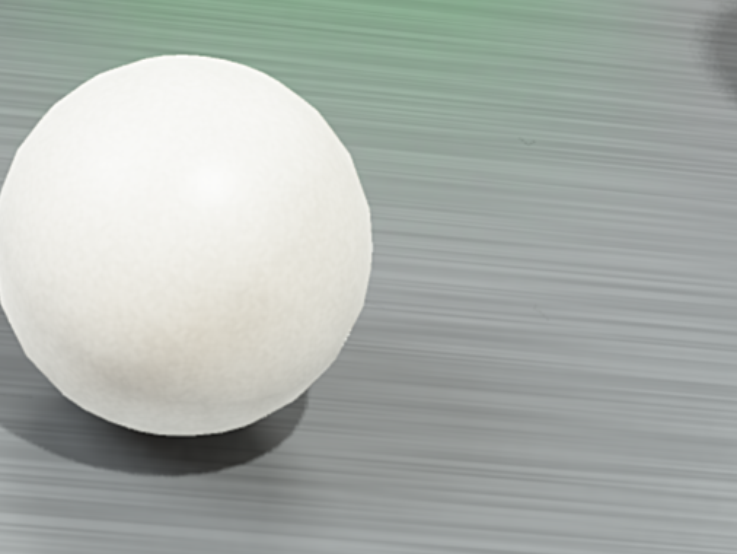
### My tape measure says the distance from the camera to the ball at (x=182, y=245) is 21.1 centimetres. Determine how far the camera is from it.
21.1 centimetres.

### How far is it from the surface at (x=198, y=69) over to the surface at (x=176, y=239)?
1.8 centimetres.

